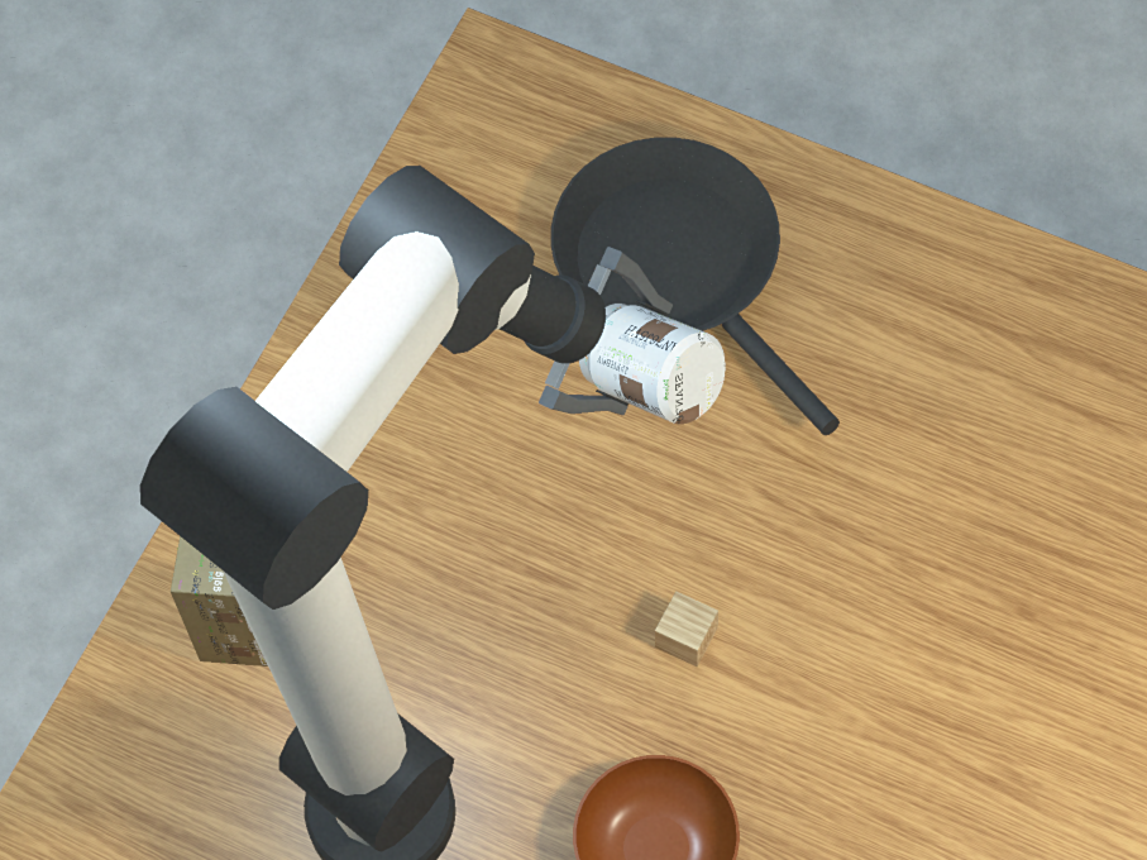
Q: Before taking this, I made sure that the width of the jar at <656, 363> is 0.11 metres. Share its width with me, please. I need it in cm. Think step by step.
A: True span ≈ 11.0 cm, as given
So the width is 11.0 cm.
